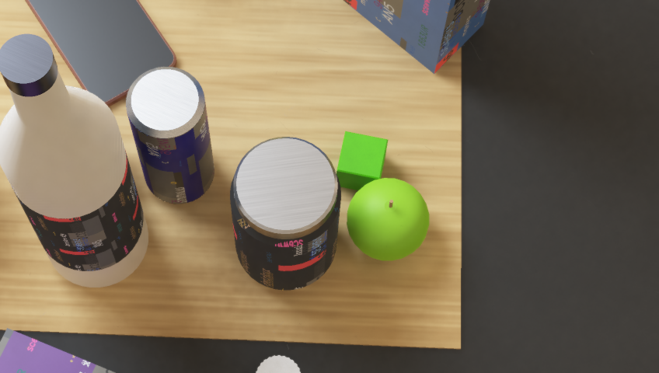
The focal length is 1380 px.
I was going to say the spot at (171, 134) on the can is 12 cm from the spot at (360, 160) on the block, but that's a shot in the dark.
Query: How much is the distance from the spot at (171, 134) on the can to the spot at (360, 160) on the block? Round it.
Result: approximately 17 cm
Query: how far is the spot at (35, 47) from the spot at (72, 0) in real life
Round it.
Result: approximately 35 cm
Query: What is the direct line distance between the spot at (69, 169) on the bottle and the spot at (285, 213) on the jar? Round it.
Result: approximately 15 cm
